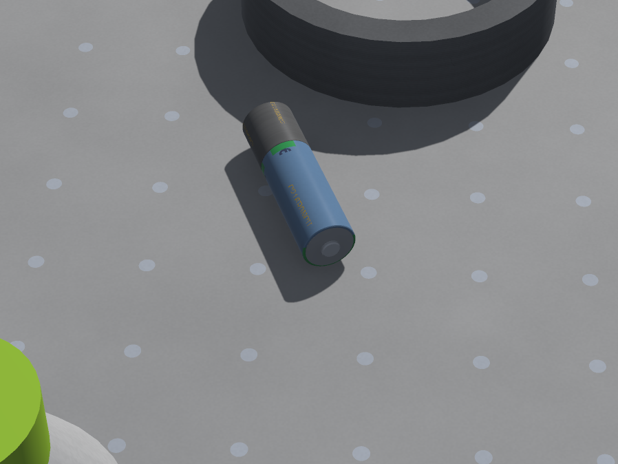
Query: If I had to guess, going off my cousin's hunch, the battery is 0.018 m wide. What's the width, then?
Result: 0.014 m
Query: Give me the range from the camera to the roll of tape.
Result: 0.468 m
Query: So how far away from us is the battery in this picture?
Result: 0.44 m
